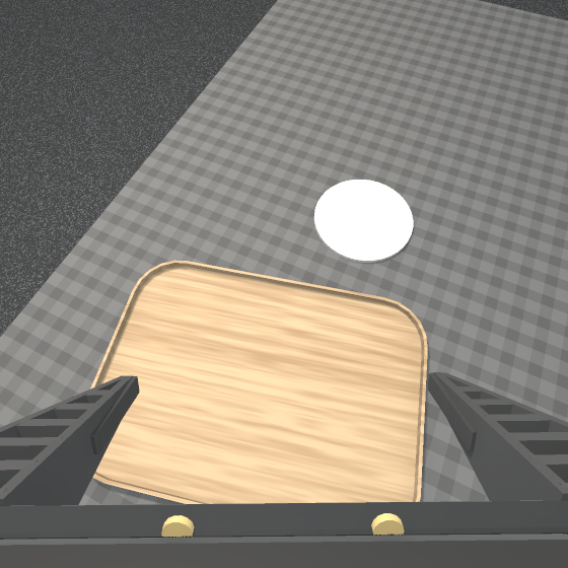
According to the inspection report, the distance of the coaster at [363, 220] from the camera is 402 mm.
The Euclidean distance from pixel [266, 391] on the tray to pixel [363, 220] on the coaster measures 208 mm.
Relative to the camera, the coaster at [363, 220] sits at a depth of 402 mm.
